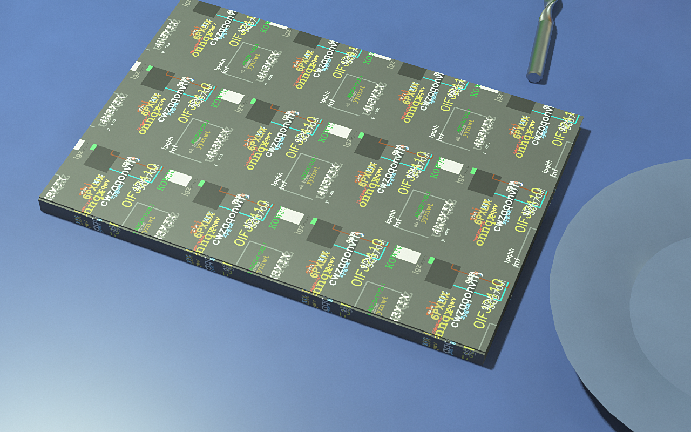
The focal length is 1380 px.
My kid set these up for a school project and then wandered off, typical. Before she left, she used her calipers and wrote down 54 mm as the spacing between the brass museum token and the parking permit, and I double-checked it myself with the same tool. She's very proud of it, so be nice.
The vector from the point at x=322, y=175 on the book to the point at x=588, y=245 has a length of 136 mm.
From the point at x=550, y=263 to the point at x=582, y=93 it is 117 mm.
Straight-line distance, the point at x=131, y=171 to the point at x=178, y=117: 42 mm.
